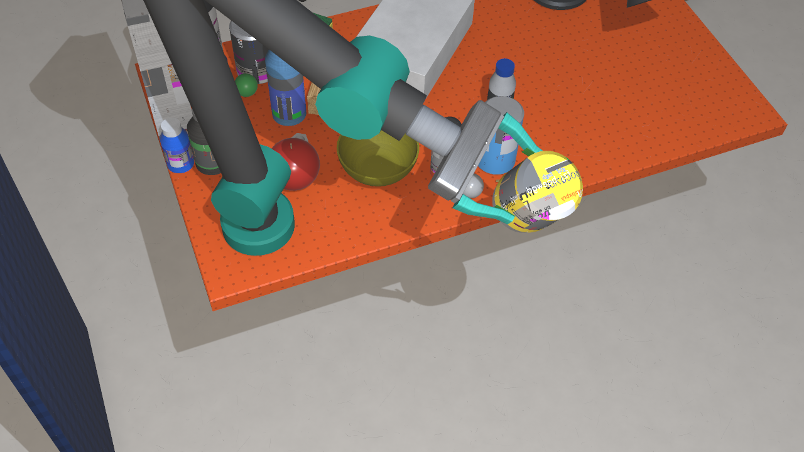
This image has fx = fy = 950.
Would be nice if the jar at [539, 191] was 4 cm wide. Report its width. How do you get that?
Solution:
Depth ≈ 113.8 cm
Edge pixels: (504, 208), (578, 170)
Span in the image = √((578 − 504)² + (208 − 170)²) = 83 px
Physical span = depth × span in the image / focal length = 113.8 × 83 / 950 = 9.9 cm
